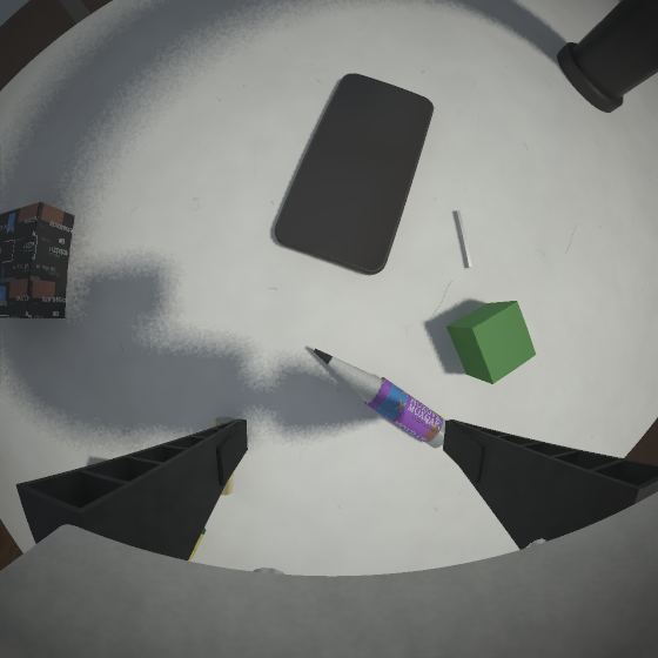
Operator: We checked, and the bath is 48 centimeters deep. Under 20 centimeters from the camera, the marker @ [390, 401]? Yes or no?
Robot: yes
